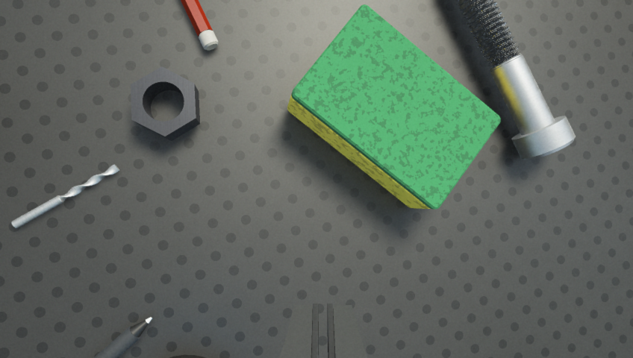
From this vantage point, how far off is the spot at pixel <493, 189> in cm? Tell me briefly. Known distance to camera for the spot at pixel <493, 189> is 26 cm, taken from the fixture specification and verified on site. You said it's 26 cm.
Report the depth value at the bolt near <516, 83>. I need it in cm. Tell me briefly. Depth: 24 cm.
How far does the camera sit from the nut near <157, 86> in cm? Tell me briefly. The camera is 22.3 cm from the nut near <157, 86>.
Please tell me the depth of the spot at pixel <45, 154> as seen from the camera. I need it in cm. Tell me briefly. The camera is 22.3 cm from the spot at pixel <45, 154>.
